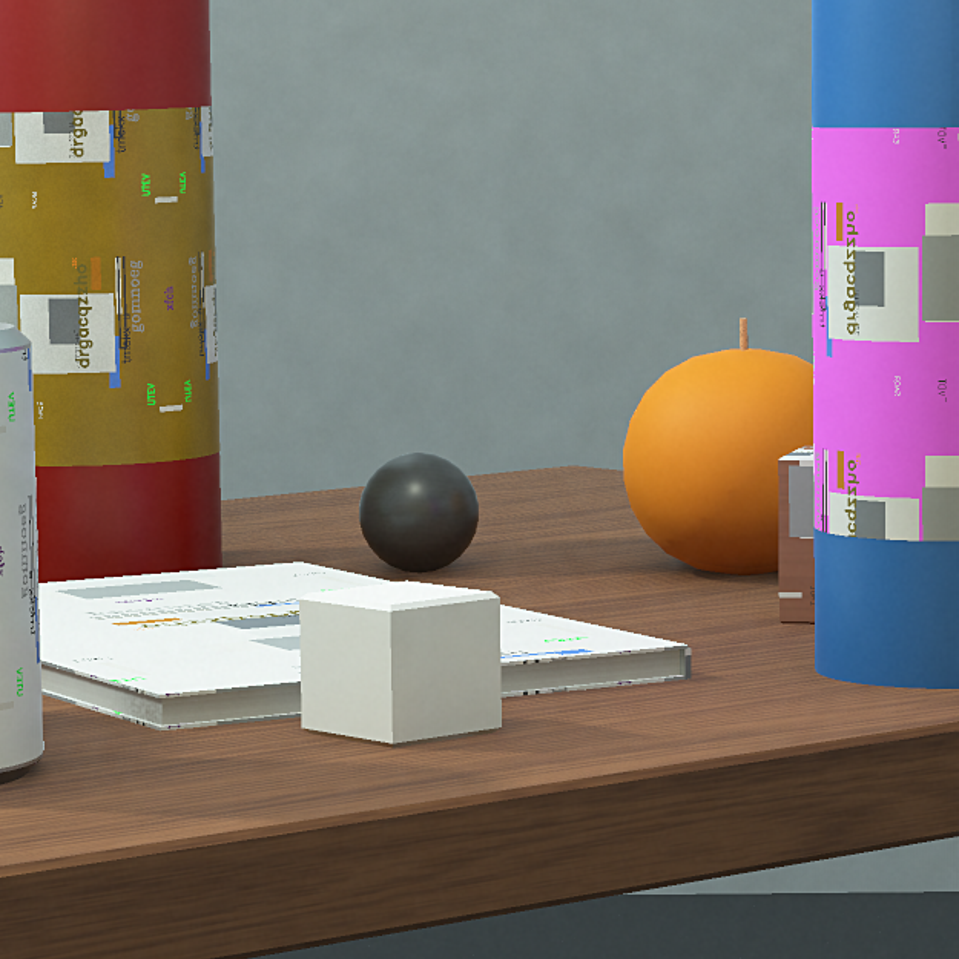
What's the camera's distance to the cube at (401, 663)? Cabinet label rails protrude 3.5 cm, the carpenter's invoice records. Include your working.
Physical size ~ 5.1 cm
Endpoints: (302, 666), (499, 662)
Apparent size = sqrt((499 - 302)**2 + (666 - 662)**2) = 197 px
Focal length ~ 4490 px
Distance = focal length * physical size / apparent size = 4490 * 5.1 / 197 = 116.2 cm
